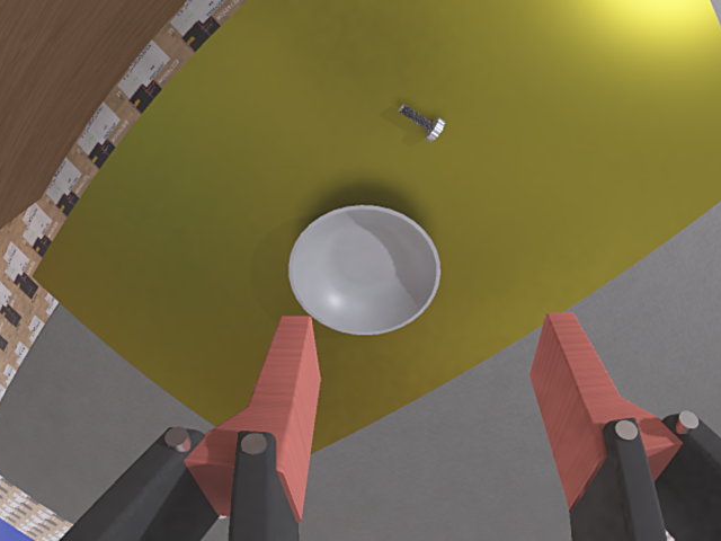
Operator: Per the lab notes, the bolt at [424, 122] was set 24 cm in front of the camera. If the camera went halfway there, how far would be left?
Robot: 12 cm
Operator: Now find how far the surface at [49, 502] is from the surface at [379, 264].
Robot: approximately 67.1 cm
